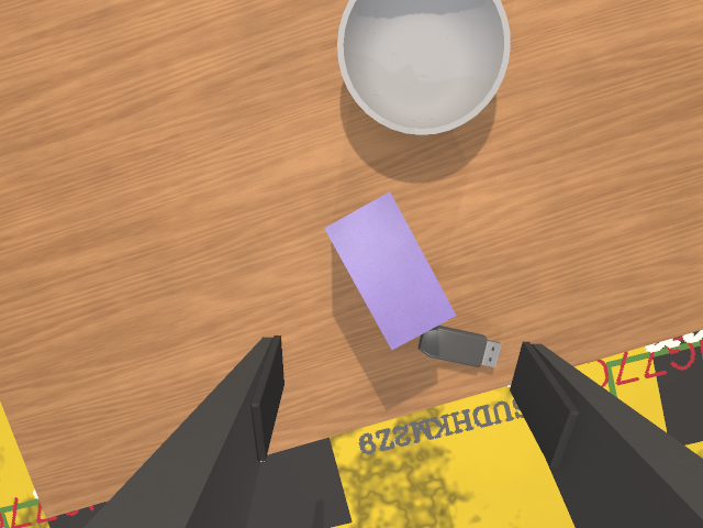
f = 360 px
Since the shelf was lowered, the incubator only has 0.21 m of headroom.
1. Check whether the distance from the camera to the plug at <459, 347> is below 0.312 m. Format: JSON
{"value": true}
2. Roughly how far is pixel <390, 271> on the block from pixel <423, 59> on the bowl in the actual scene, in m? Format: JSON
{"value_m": 0.118}
